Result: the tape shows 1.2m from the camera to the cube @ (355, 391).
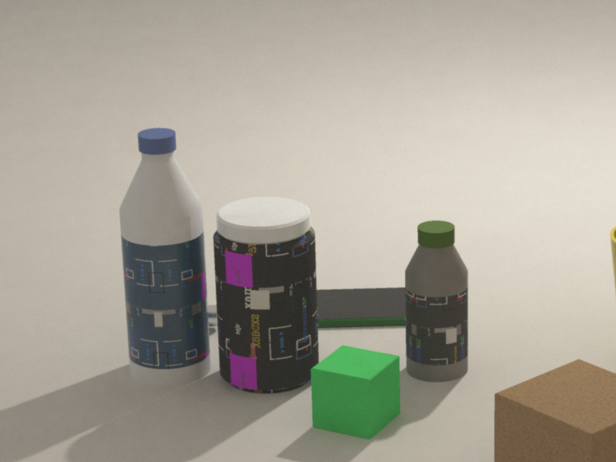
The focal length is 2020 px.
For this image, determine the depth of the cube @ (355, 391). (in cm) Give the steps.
Distance from the camera ≈ 120.0 cm, as given
Answer: 120.0 cm
